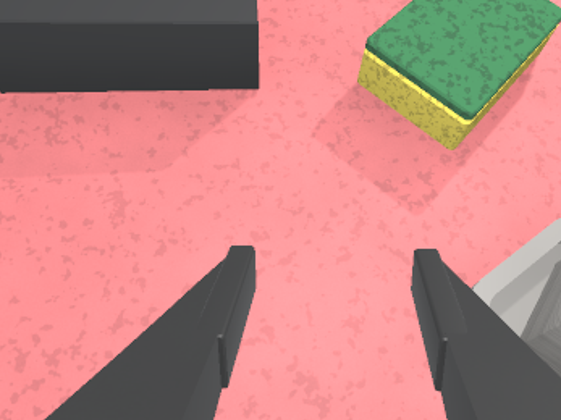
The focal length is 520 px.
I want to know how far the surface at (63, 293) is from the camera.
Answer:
About 0.212 metres.
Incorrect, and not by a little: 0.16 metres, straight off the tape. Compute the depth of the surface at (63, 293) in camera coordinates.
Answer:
0.16 metres.
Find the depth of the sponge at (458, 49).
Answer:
About 0.176 metres.
